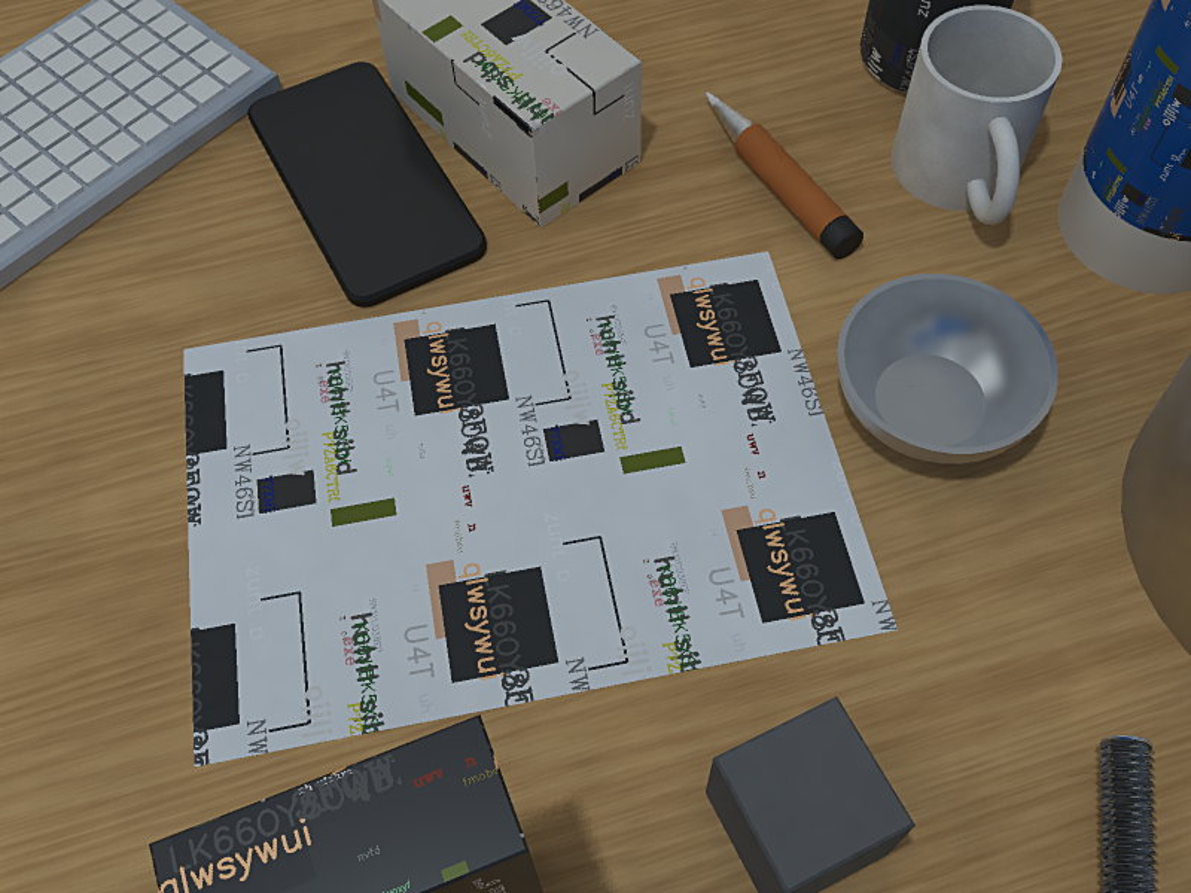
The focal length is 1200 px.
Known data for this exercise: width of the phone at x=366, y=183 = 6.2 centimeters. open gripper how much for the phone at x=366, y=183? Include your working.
Actual size ~ 6.2 cm (as stated)
There's nothing to calculate: the width is 6.2 cm.
